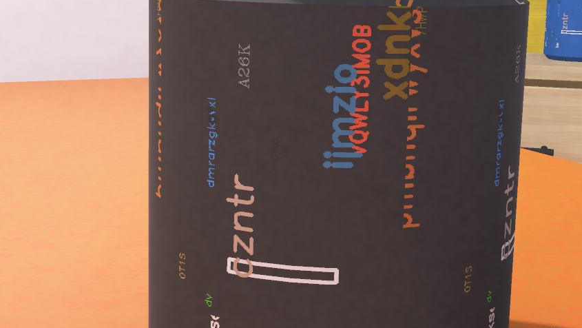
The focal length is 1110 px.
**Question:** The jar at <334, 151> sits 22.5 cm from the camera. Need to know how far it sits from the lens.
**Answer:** 22.5 cm.

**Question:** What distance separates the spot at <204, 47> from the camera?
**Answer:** The camera is 23.2 cm from the spot at <204, 47>.

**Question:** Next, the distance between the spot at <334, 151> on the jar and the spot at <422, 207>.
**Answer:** It comes to 2.3 cm.

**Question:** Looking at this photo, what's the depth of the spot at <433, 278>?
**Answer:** The depth is 23.5 cm.

